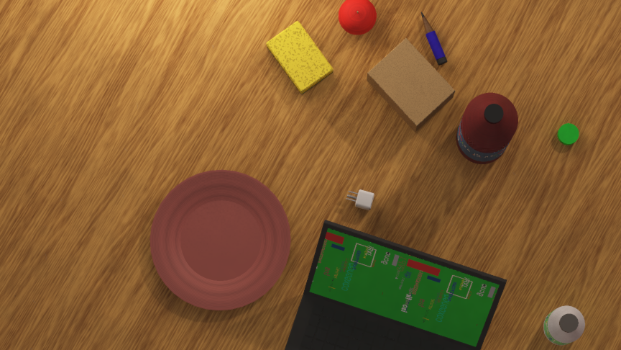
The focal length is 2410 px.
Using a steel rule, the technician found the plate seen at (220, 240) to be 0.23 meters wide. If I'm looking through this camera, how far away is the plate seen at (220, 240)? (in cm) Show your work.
Real span ≈ 23.0 cm (from the question)
Endpoints: (150, 240), (290, 240)
Span in the image = 290 − 150 = 140 px
Distance from the camera = focal length × real span ÷ span in the image = 2410 × 23.0 ÷ 140 = 395.9 cm
